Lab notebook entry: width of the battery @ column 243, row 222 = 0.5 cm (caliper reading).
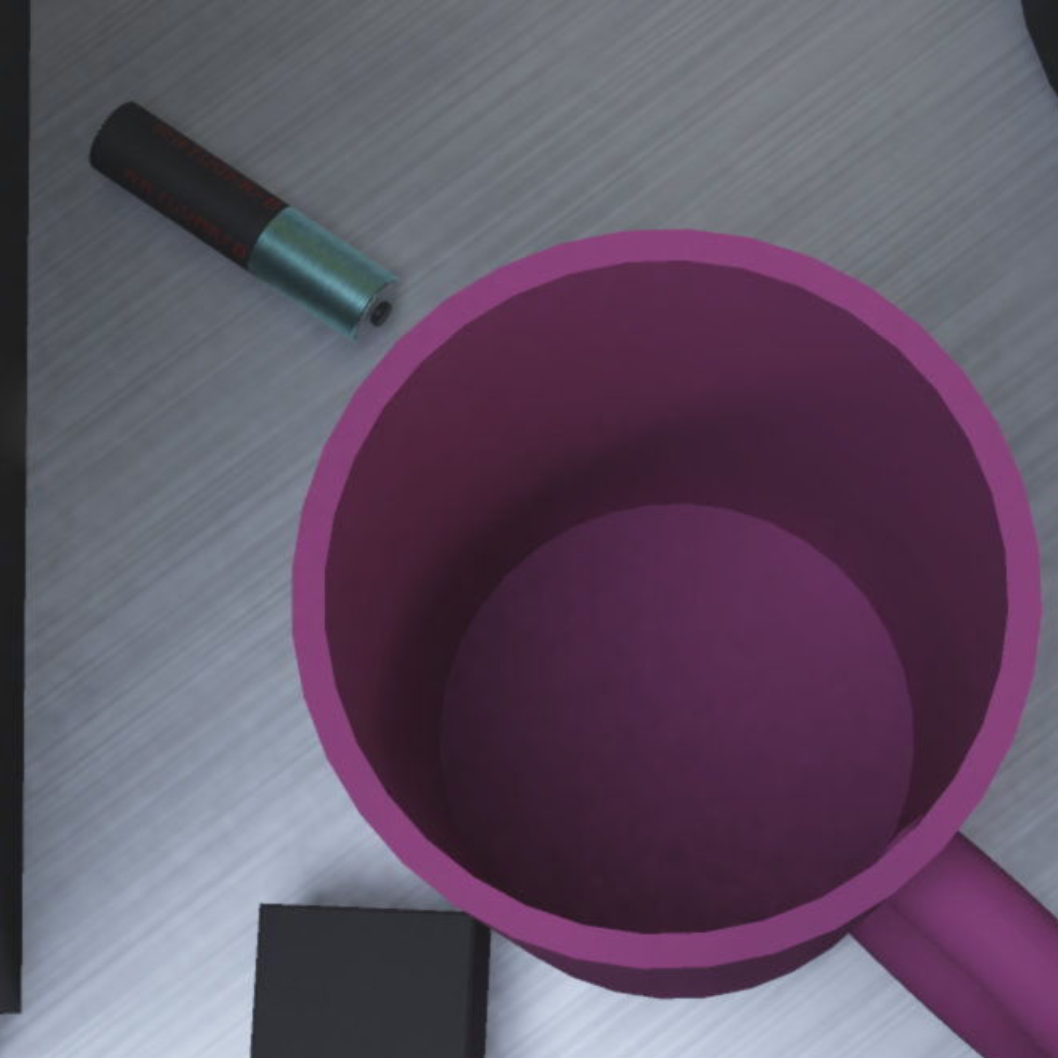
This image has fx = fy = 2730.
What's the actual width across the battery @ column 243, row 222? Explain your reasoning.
Real size ≈ 0.5 cm, as given
So the width is 0.5 cm.
